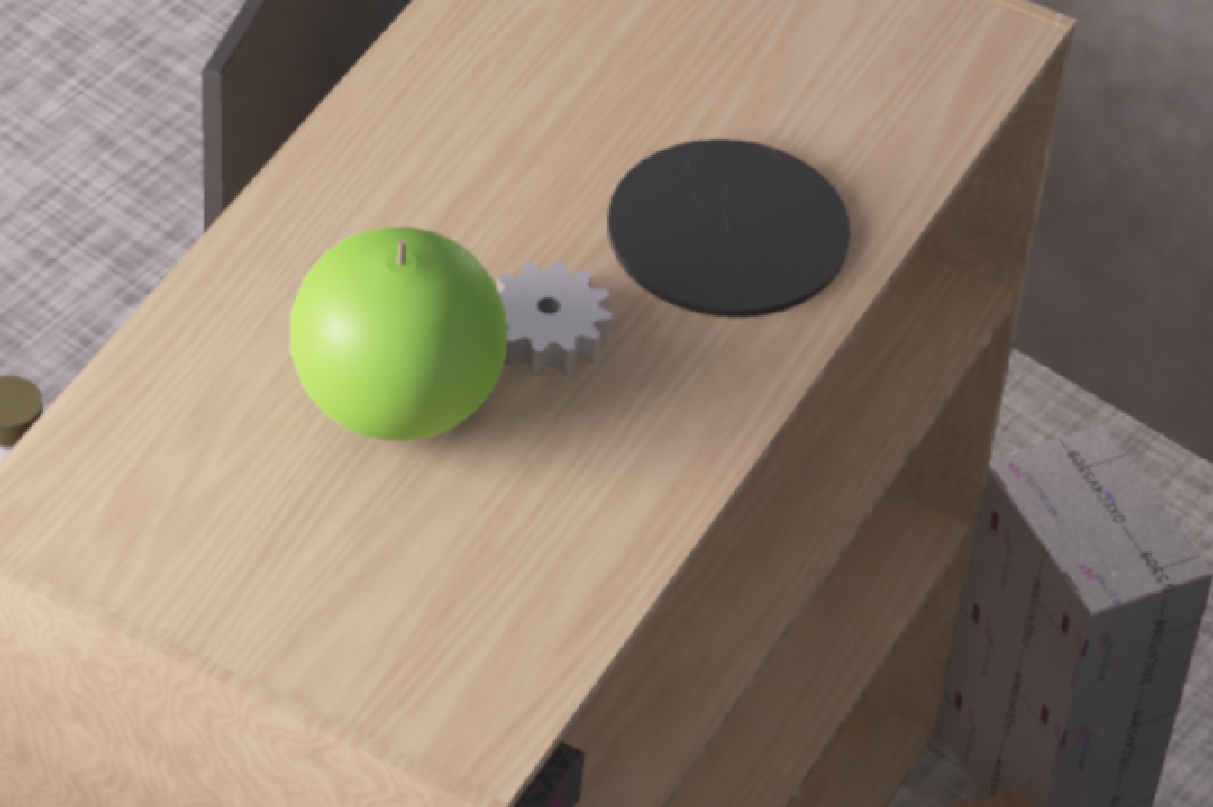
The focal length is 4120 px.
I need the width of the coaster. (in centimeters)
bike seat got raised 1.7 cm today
9 centimetres
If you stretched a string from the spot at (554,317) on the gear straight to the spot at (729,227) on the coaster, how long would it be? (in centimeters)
9 centimetres
